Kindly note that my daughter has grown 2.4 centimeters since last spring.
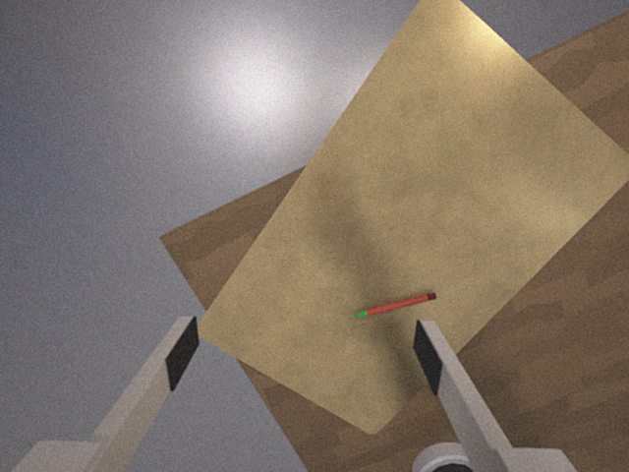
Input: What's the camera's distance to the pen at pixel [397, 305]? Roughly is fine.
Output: Looks like 35 centimeters.
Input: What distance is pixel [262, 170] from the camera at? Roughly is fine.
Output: I'd estimate 120 centimeters.
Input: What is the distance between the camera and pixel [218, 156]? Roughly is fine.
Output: Around 119 centimeters.
